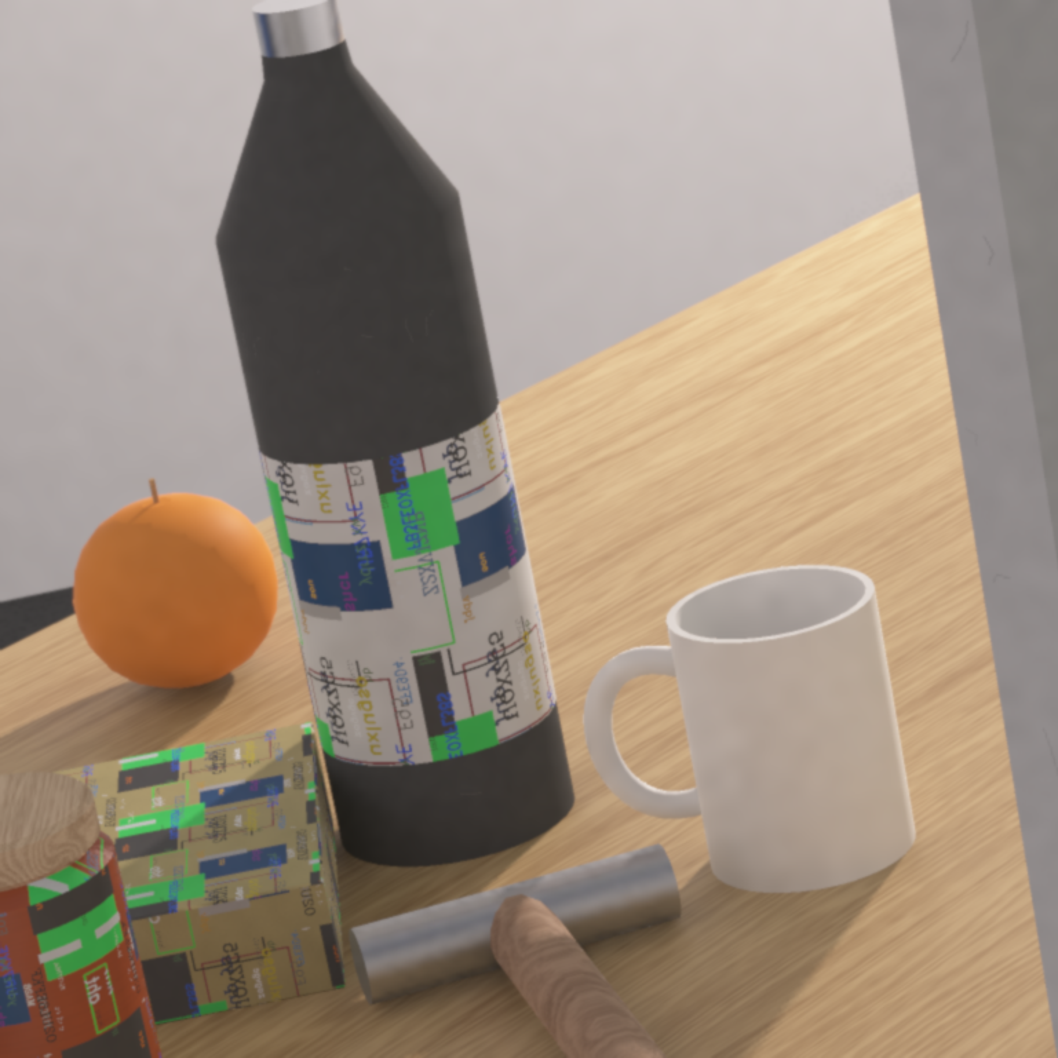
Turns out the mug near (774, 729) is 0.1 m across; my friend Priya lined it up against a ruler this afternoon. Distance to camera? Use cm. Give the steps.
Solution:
True span = 10.0 cm (as stated)
Edge pixels: (592, 762), (894, 712)
Span in the image = √((894 - 592)² + (762 - 712)²) = 306 px
Focal length ≈ 4600 px
Distance from the camera = focal length × true span / span in the image = 4600 × 10.0 / 306 = 150.3 cm
